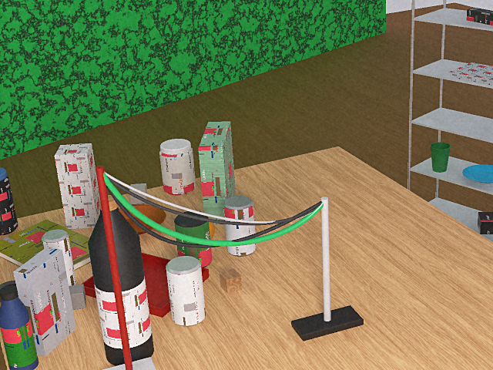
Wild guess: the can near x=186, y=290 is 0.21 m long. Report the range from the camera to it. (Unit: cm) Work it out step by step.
Real span ≈ 13.4 cm
Edge pixels: (182, 256), (190, 325)
Span in pixels = √((190 − 182)² + (325 − 256)²) = 69 px
Focal length ≈ 790 px
Depth = focal length × real span / span in pixels = 790 × 13.4 / 69 = 153.4 cm
